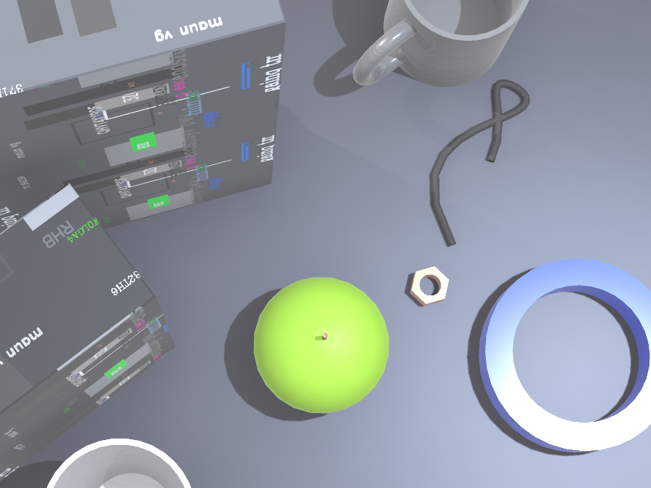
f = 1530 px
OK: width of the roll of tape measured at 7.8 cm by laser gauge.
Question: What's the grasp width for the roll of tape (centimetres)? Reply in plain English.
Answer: The roll of tape has a width of 7.8 cm.

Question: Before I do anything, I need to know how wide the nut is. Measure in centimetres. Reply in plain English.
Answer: The true width of the nut is 1.6 cm.

